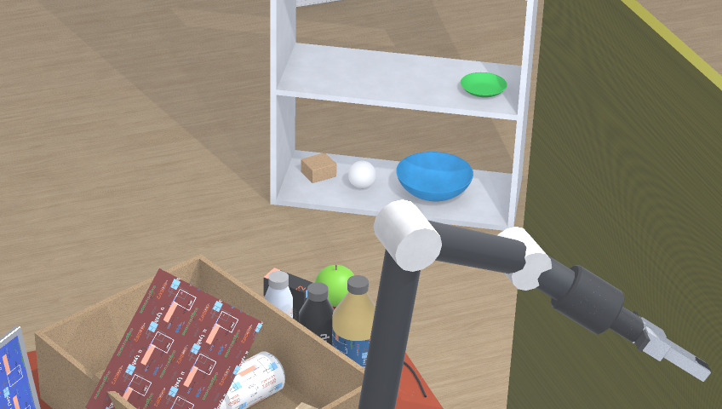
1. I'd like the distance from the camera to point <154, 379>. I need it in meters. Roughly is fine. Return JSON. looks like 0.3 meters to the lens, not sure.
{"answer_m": 2.4}
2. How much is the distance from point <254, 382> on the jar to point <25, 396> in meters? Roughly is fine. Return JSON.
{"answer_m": 0.3}
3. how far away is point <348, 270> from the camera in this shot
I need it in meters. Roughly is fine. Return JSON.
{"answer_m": 2.8}
